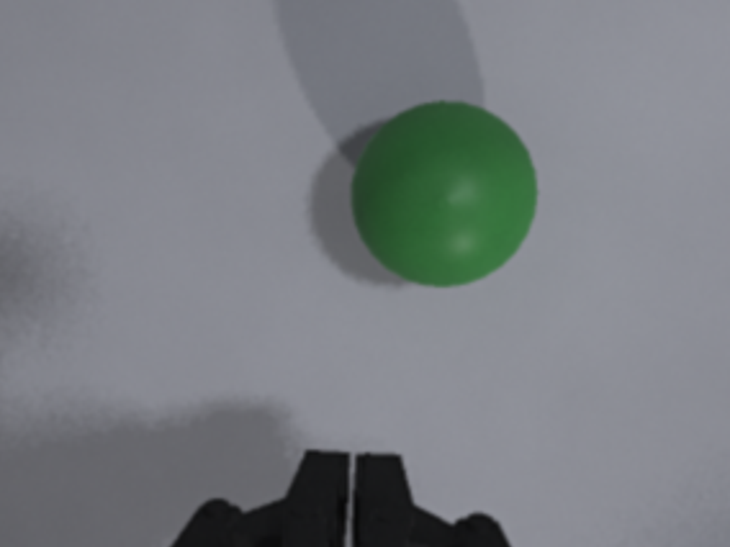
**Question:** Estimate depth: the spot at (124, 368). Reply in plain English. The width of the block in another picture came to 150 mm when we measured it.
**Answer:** 250 mm from the camera.

